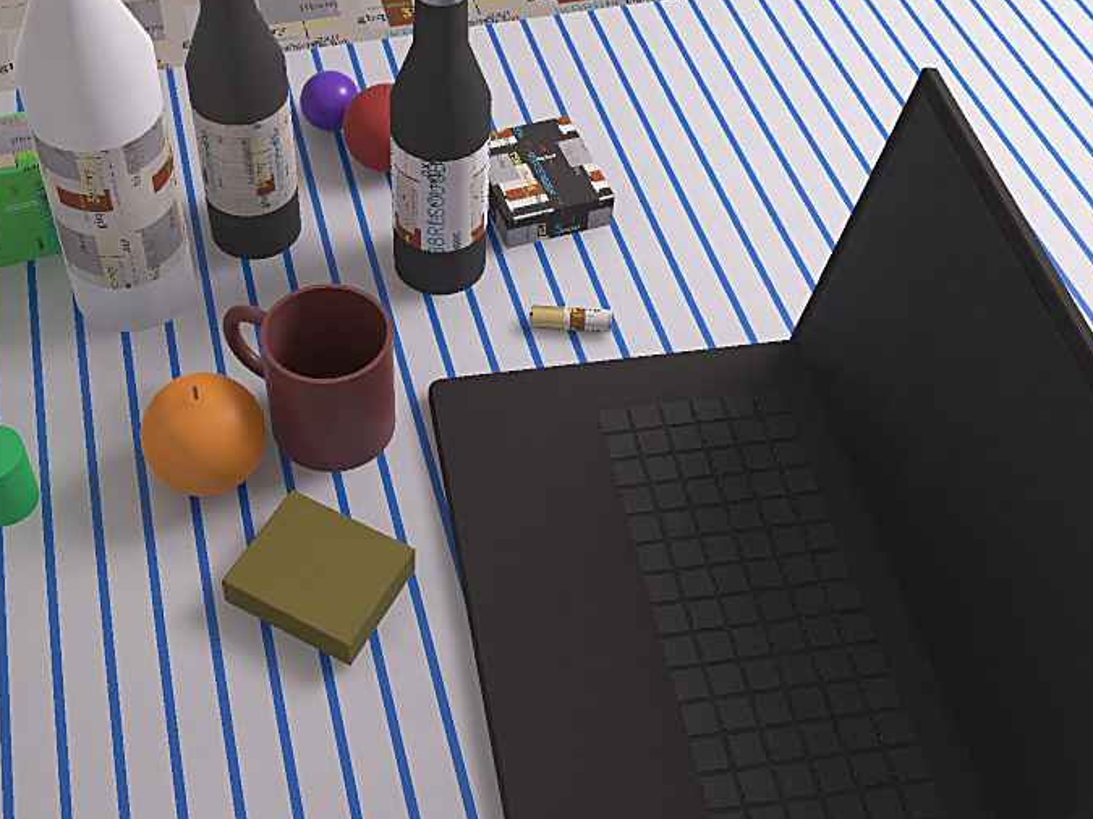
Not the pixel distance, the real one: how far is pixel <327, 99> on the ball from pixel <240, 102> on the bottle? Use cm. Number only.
15.8

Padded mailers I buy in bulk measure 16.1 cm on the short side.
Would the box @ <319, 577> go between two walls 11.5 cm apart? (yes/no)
yes

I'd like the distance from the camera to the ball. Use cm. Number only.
100.6

